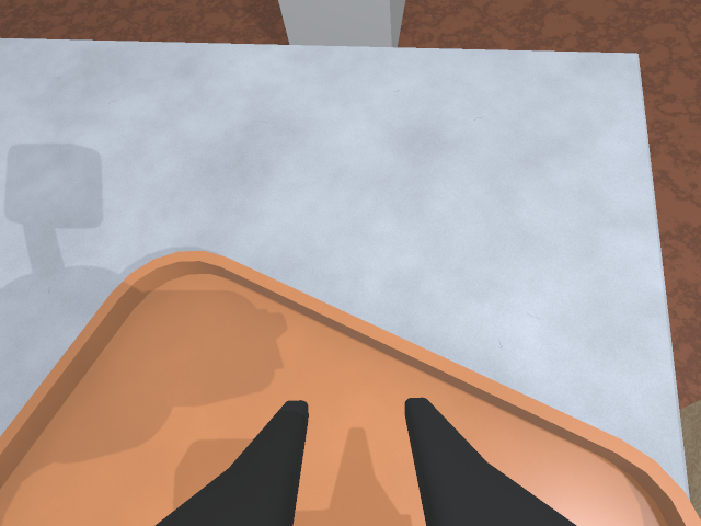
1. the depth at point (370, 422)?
228mm.
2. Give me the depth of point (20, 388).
257mm.
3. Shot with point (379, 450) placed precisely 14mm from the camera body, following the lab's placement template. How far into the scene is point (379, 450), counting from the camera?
That 14mm doesn't fit this picture. I'd estimate 222mm.
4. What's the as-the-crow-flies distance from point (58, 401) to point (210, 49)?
243mm.
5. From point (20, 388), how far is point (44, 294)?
51mm.
